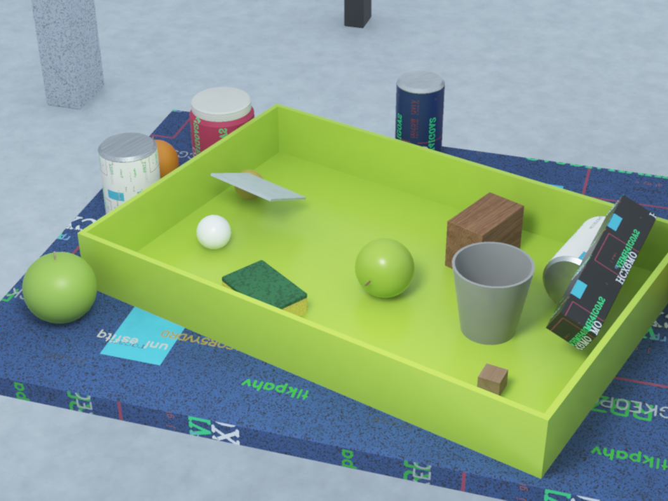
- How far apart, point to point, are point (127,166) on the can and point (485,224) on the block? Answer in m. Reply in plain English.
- In the real scene, point (127,166) on the can and point (485,224) on the block are separated by 0.45 m, point to point.
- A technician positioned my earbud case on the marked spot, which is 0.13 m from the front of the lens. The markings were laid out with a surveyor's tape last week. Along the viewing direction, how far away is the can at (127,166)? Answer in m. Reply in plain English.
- In camera coordinates, the can at (127,166) has a depth of 1.49 m.
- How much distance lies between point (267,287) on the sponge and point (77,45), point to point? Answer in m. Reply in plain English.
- Measured point to point, point (267,287) on the sponge and point (77,45) are 2.45 m apart.
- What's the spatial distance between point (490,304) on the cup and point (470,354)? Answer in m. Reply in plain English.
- Measured point to point, point (490,304) on the cup and point (470,354) are 0.07 m apart.
